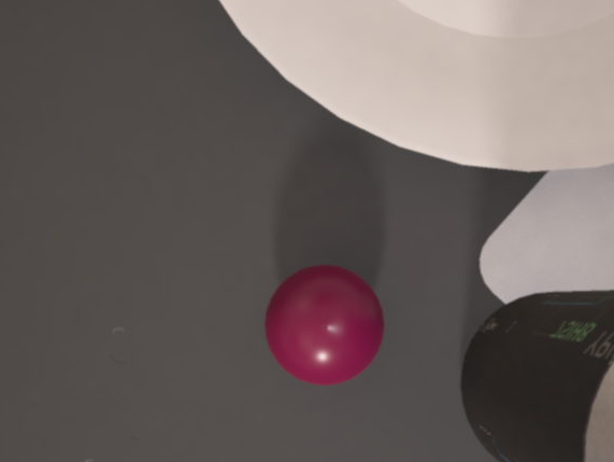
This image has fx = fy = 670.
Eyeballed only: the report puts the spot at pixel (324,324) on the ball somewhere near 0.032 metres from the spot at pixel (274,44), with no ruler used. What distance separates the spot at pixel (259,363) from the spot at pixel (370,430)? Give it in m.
0.046 metres
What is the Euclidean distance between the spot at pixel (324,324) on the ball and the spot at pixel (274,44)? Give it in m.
0.097 metres
